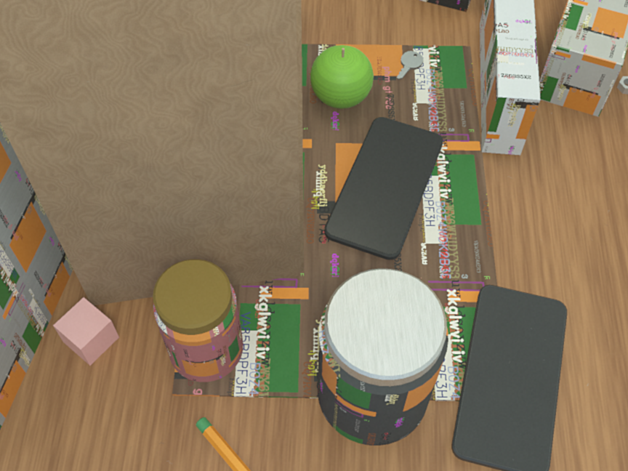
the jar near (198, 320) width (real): 5.8 cm
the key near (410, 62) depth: 84.9 cm
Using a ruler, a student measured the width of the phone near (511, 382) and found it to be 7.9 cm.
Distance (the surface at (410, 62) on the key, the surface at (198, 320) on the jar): 42.1 cm
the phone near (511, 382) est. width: 7.9 cm
